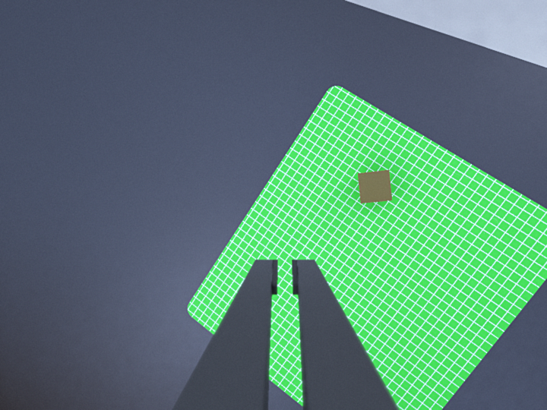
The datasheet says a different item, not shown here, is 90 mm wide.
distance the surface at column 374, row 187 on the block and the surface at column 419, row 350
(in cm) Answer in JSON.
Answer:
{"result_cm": 19.4}
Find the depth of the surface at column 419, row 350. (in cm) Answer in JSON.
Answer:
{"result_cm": 42}
